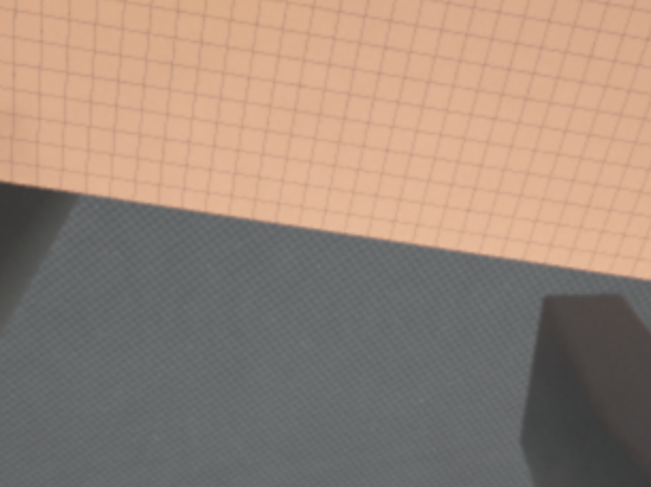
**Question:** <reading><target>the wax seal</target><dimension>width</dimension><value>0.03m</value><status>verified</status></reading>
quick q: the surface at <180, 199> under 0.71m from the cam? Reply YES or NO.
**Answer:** YES.

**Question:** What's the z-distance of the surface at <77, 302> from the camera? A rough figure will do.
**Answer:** About 1.43m.

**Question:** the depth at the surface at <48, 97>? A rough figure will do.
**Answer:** About 0.42m.

